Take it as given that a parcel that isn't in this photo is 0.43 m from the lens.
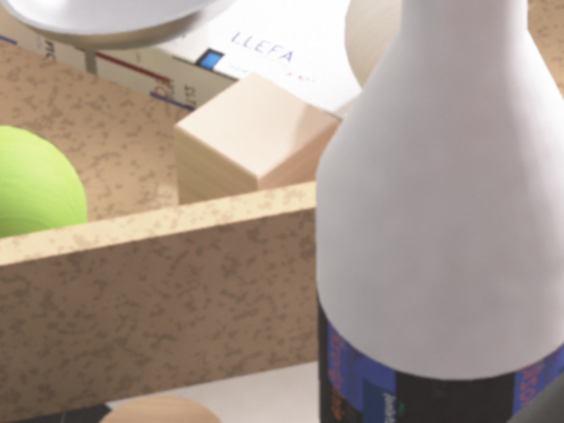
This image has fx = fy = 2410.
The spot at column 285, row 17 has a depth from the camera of 0.943 m.
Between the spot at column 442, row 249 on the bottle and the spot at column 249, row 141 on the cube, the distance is 0.263 m.
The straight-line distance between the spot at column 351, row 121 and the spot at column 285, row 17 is 0.321 m.
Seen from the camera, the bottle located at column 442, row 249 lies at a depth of 0.613 m.
